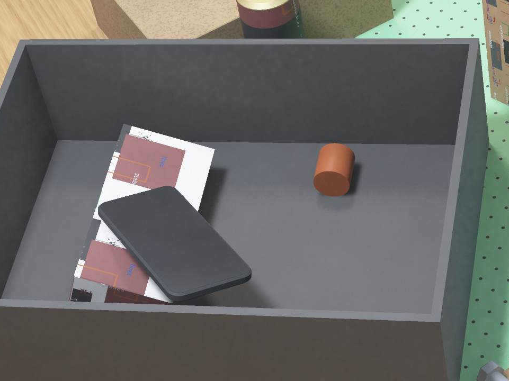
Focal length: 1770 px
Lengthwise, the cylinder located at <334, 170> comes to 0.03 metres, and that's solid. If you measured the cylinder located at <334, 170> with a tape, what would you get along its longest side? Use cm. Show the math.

Actual span = 3.0 cm (as stated)
Answer: 3.0 cm
